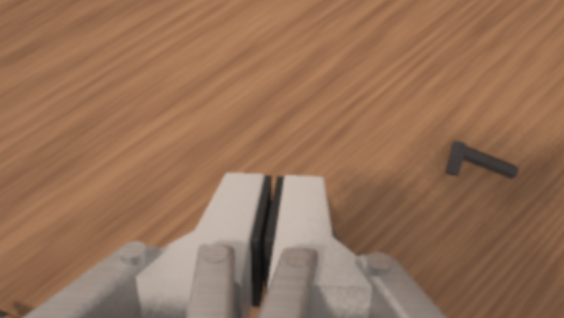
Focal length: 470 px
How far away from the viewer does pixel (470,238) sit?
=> 9.6in
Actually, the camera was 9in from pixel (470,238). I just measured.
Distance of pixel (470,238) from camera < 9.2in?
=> yes
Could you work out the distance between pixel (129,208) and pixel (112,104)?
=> 1.6in
